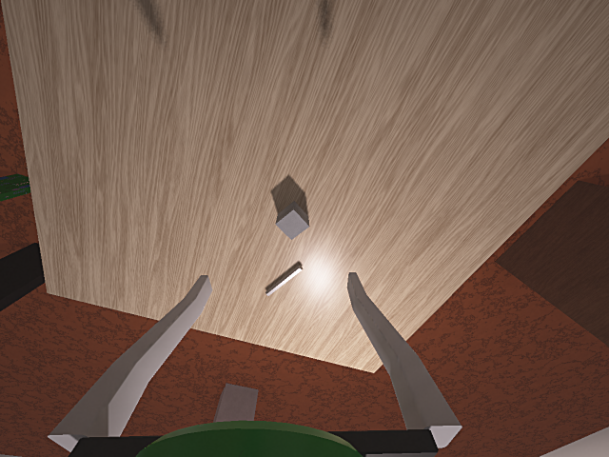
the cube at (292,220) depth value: 9.4in
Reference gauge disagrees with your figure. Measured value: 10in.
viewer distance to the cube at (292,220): 10in
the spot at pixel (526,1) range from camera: 7.5in
